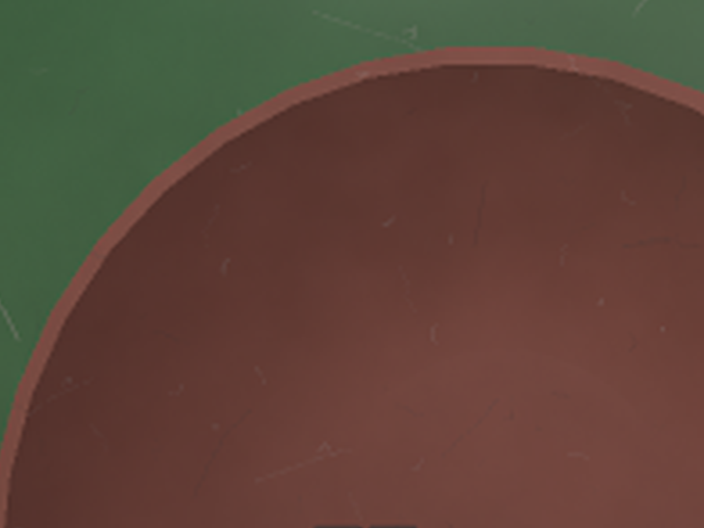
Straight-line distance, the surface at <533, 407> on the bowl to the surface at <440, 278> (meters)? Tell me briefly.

~0.03 metres

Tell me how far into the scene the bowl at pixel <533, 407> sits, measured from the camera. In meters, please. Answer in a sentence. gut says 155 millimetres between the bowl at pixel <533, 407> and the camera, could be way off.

I'd say 0.239 metres.

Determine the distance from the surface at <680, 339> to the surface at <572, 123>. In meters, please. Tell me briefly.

Straight line: 0.046 metres.

